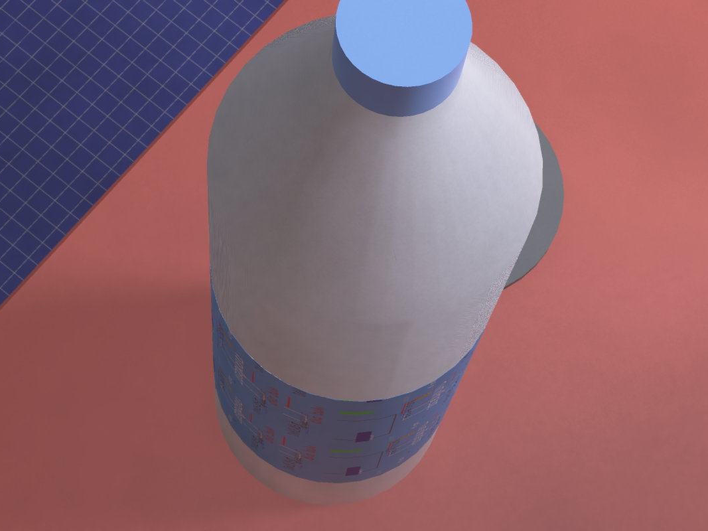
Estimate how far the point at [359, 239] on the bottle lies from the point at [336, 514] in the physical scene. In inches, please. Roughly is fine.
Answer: 10 inches
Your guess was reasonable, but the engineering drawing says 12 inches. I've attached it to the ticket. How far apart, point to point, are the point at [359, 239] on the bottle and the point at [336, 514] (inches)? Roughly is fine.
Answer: 12 inches
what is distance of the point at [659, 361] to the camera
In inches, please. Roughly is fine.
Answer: 32 inches
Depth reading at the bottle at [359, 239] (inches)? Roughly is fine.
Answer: 20 inches
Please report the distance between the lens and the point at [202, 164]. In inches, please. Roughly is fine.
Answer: 33 inches
